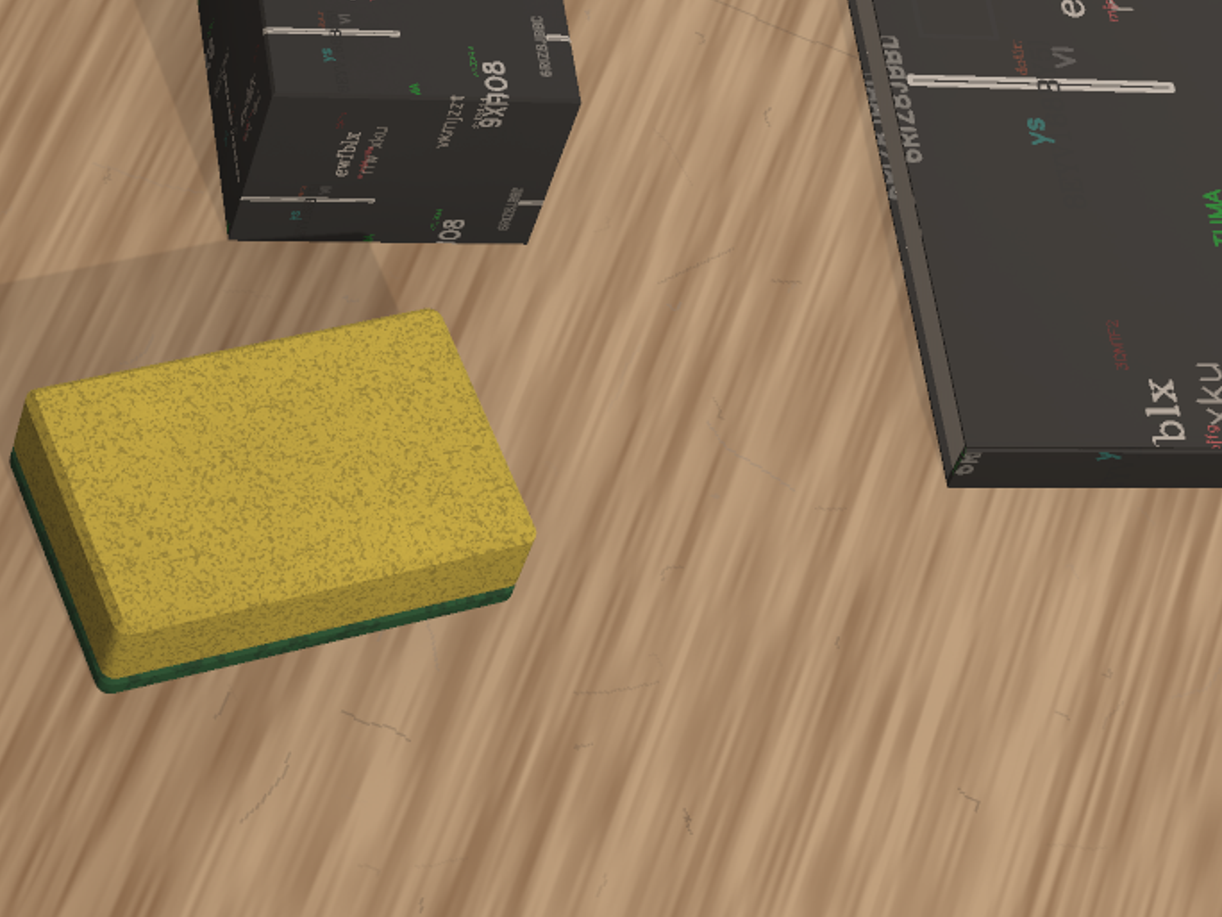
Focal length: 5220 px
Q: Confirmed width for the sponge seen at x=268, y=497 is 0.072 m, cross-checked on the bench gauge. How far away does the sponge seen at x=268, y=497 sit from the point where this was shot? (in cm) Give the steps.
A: Actual size = 7.2 cm (your figure)
Endpoints: (237, 347), (307, 646)
Size in pixels = sqrt((307 - 237)^2 + (646 - 347)^2) = 307 px
Depth = focal length * actual size / size in pixels = 5220 * 7.2 / 307 = 122.4 cm
